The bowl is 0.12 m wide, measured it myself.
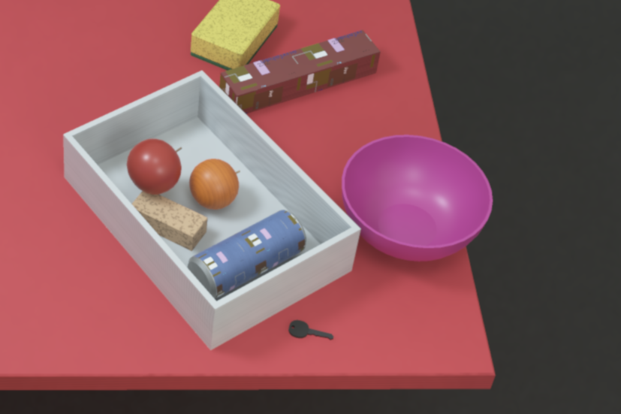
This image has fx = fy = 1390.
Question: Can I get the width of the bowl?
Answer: 0.12 m

